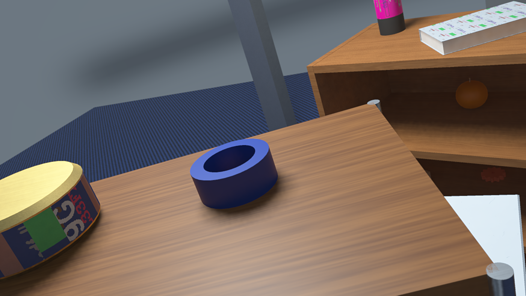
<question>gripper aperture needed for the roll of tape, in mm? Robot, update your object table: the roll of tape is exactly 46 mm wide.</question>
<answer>46 mm.</answer>
